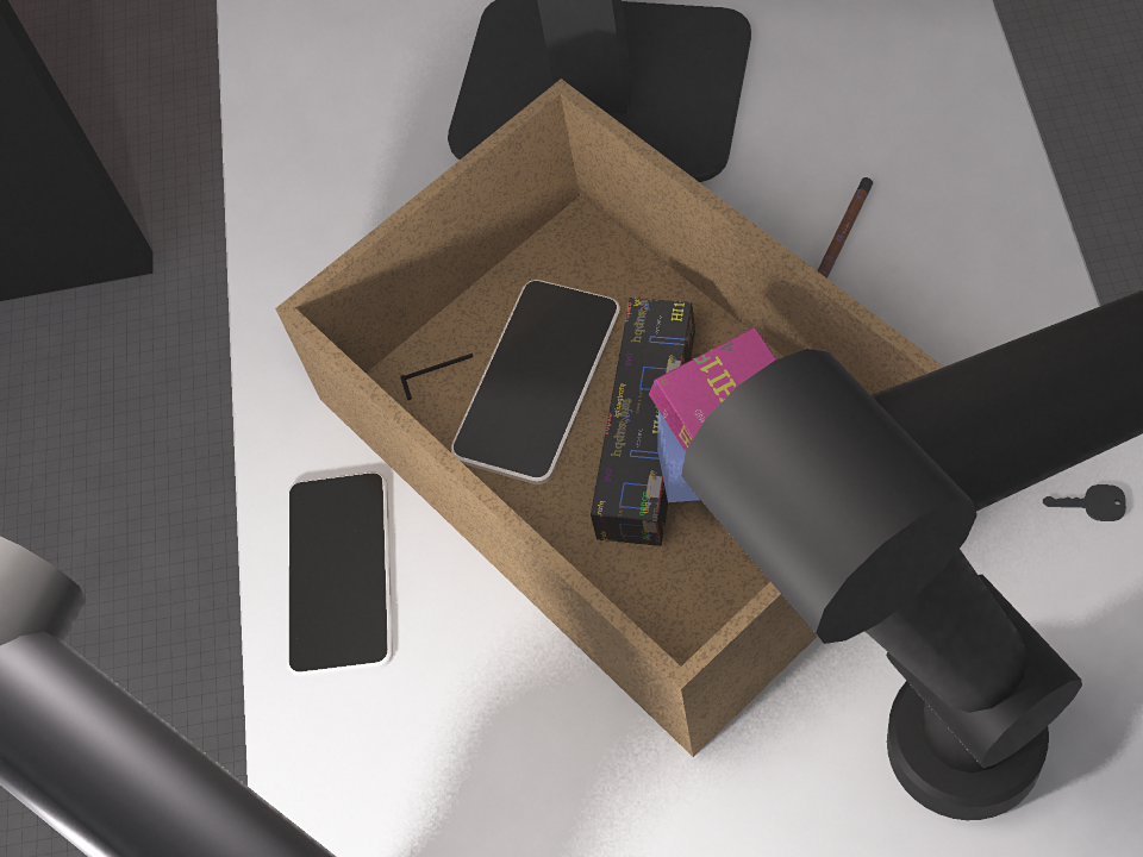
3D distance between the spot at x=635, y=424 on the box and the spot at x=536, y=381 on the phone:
3.8 in
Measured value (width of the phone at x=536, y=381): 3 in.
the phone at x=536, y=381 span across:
3 in
